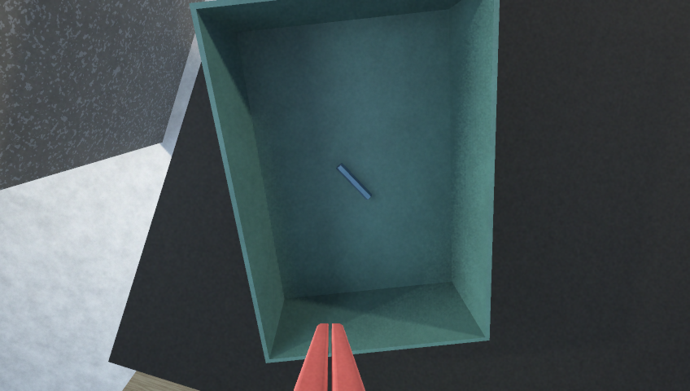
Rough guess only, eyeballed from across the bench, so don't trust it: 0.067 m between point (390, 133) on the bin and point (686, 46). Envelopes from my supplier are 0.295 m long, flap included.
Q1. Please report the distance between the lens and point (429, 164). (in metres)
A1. 0.324

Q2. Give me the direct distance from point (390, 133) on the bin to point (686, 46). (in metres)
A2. 0.272

